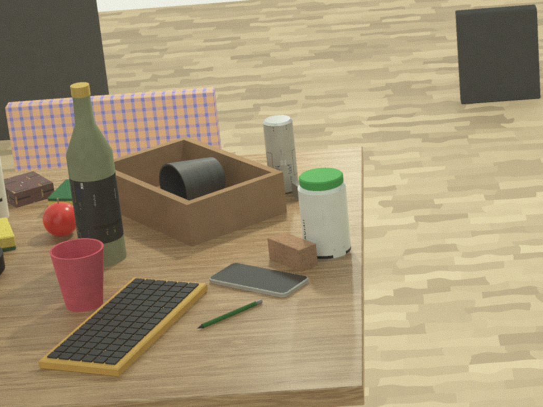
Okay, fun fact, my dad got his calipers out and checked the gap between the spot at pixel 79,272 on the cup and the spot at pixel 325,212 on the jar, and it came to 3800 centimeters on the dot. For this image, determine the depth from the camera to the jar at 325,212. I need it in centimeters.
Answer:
272 centimeters
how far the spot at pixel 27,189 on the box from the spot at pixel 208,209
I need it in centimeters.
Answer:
42 centimeters
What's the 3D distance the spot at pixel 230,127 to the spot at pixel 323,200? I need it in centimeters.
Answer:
313 centimeters
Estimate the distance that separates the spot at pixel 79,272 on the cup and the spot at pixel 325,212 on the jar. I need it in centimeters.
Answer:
That 3800 centimeters doesn't fit this picture. I'd estimate 40 centimeters.
